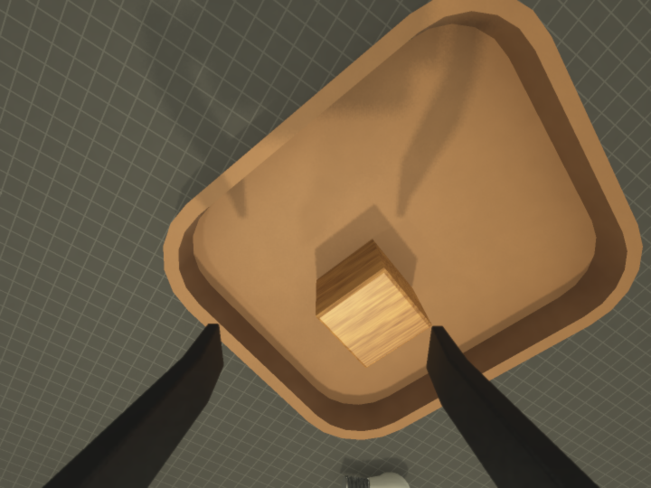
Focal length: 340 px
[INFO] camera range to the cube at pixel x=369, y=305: 6 inches.
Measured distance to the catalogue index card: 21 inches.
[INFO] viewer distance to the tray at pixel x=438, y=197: 7 inches.
